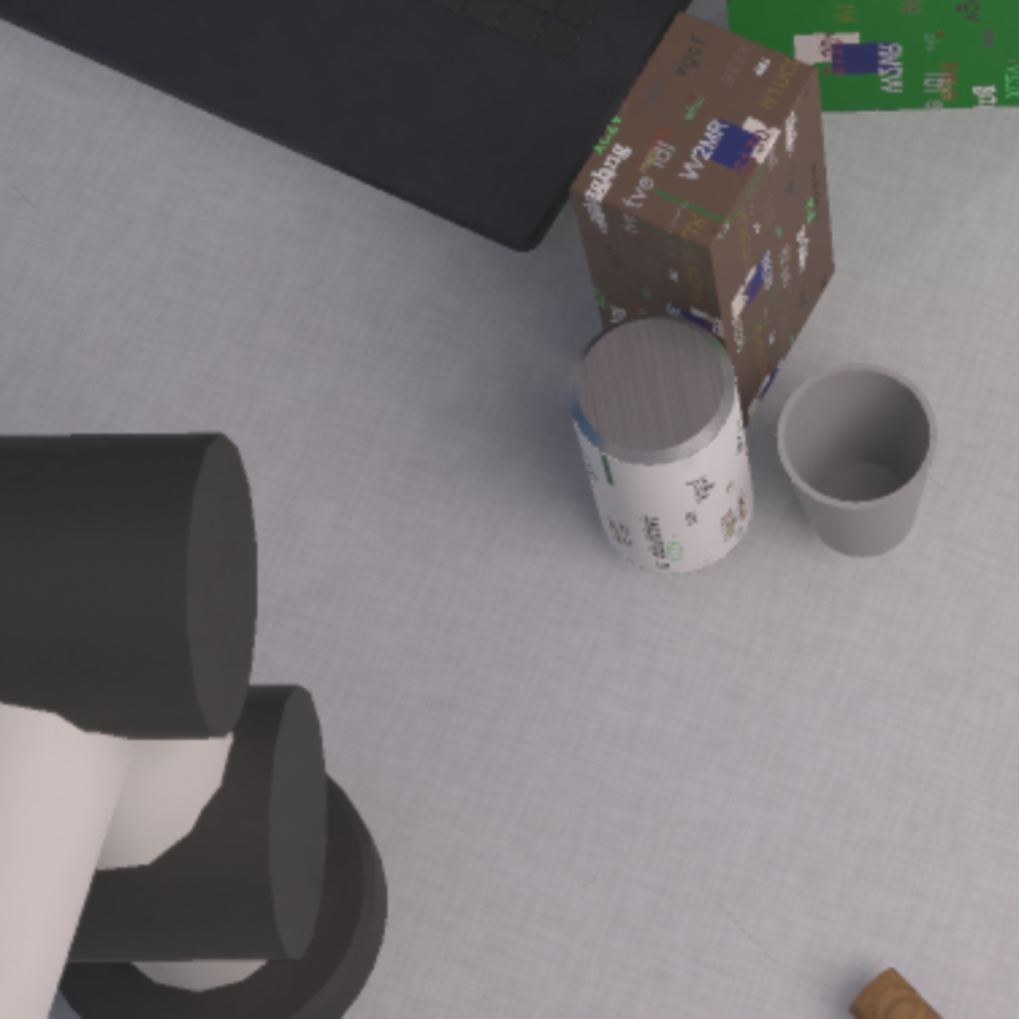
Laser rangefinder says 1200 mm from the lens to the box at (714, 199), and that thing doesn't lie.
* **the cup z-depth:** 1334 mm
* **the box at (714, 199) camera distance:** 1200 mm
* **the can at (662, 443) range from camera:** 1214 mm
